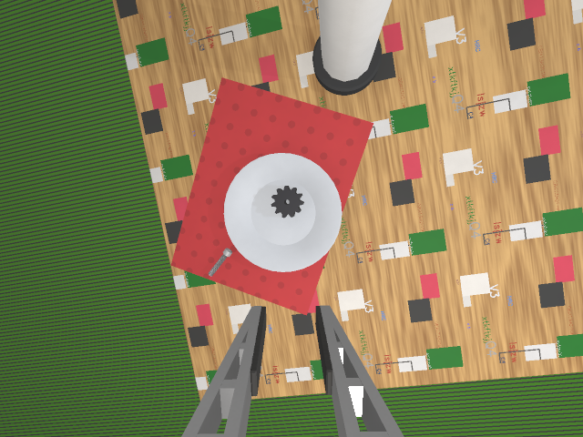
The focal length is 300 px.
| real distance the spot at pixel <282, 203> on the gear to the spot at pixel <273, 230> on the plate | 4.9 centimetres. |
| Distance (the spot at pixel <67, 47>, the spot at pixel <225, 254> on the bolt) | 118.3 centimetres. |
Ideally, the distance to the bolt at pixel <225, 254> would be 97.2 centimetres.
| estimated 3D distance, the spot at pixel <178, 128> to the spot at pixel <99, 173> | 87.7 centimetres. |
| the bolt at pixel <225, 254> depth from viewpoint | 44.9 centimetres. |
